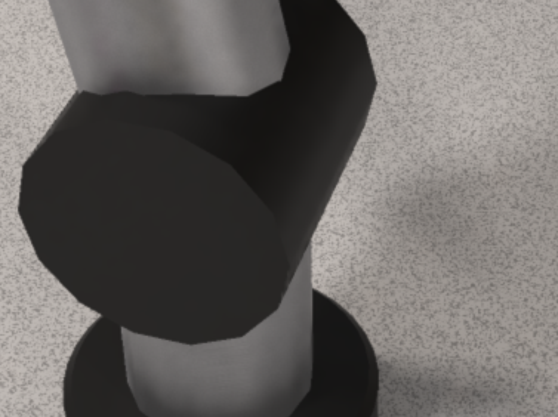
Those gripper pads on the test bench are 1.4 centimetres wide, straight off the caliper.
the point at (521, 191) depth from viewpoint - 78.9 centimetres
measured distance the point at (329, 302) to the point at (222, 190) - 17.5 centimetres
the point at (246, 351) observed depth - 59.9 centimetres
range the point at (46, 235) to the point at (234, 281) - 6.8 centimetres
